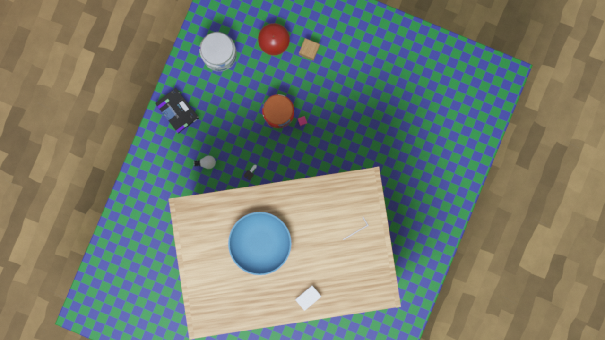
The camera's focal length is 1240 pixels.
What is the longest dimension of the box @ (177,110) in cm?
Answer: 10 centimeters
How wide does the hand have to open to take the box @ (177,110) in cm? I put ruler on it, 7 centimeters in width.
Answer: 7 centimeters
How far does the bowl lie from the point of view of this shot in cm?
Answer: 269 centimeters
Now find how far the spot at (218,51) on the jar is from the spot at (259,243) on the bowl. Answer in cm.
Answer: 71 centimeters
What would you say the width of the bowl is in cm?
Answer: 13 centimeters
